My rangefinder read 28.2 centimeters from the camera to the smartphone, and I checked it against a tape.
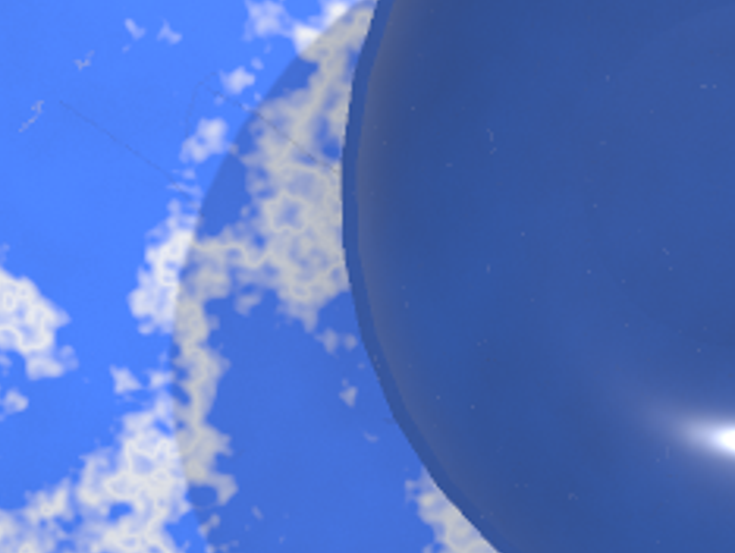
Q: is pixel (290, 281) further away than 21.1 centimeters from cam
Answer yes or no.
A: Yes.
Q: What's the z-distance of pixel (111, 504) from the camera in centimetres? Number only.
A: 29.8
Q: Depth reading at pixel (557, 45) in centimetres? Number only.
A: 28.2
